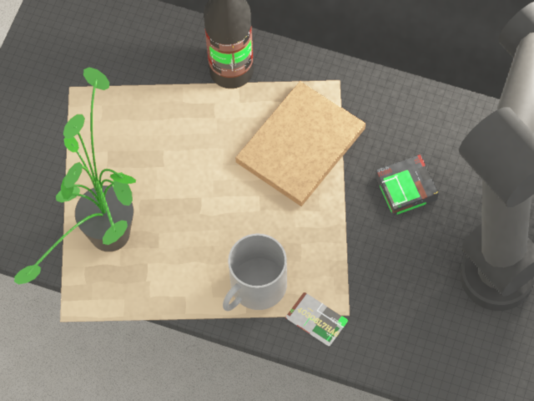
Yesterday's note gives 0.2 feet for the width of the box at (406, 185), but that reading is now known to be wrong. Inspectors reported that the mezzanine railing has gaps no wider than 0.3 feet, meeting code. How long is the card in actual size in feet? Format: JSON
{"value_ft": 0.3}

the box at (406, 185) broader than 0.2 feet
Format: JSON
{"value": true}

